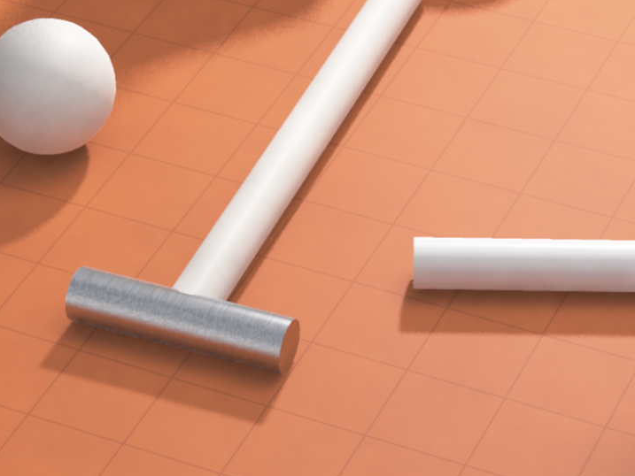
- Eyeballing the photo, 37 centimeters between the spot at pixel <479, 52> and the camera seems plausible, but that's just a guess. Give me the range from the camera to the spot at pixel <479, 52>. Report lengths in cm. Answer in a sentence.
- The camera is separated from the spot at pixel <479, 52> by 150 cm.
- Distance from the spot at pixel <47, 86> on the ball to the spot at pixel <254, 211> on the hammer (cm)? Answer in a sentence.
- The 3D distance between the spot at pixel <254, 211> on the hammer and the spot at pixel <47, 86> on the ball comes to 13 cm.
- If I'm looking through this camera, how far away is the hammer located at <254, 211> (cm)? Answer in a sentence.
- In camera coordinates, the hammer located at <254, 211> has a depth of 136 cm.
